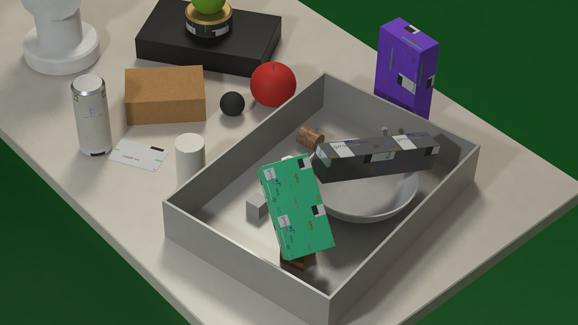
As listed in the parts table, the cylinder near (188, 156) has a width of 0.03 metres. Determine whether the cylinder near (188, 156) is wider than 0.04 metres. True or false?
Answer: False
